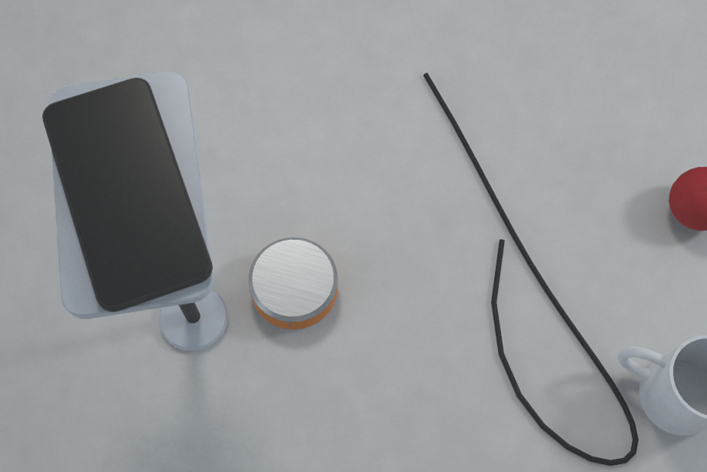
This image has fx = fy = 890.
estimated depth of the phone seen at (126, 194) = 22.4 inches
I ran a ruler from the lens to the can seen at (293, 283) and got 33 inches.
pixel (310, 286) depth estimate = 33 inches
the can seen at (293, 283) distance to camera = 33 inches
